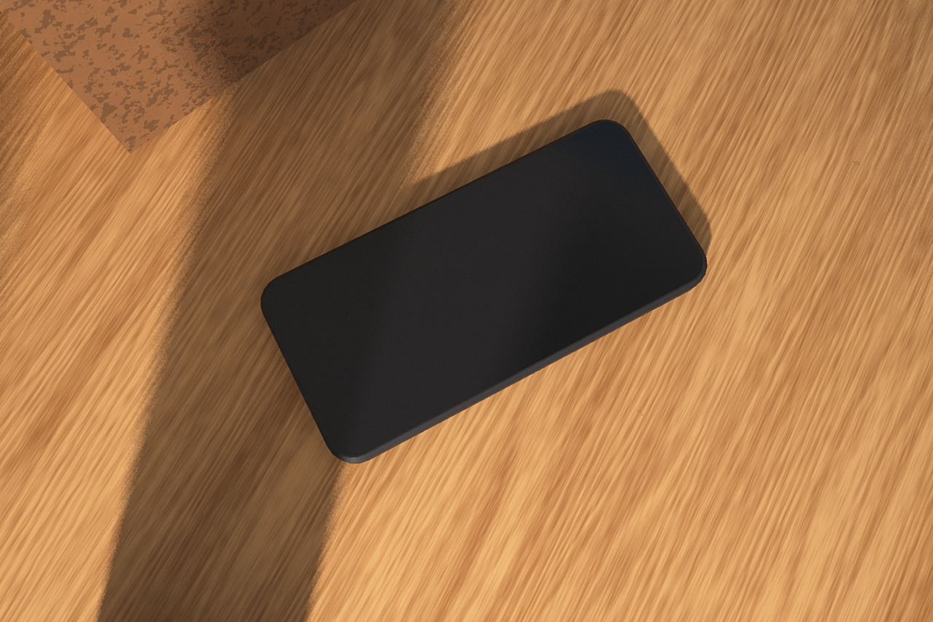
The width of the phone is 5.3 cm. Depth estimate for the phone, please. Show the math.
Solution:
Actual size = 5.3 cm (from the question)
Edges: (439, 198), (528, 375)
Size in the image = √((528 - 439)² + (375 - 198)²) = 198 px
Focal length ≈ 820 px
Distance from the camera = focal length · actual size / size in the image = 820 · 5.3 / 198 = 21.9 cm
